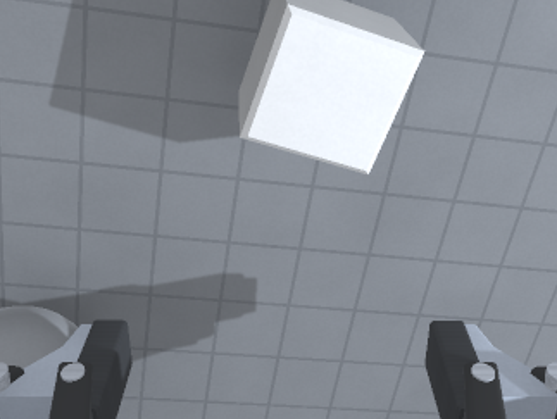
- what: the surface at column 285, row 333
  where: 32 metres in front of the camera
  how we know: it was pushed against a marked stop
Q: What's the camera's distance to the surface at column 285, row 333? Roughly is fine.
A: I think there's been a mix-up: it looks like 0.19 metres, not 32 metres.
